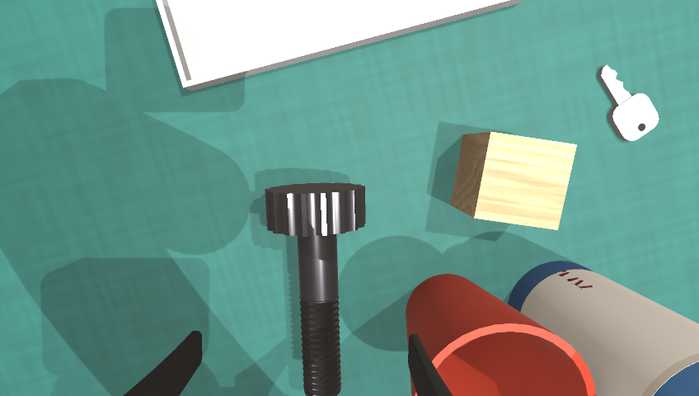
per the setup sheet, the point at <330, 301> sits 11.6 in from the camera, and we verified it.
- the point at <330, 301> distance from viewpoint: 11.6 in
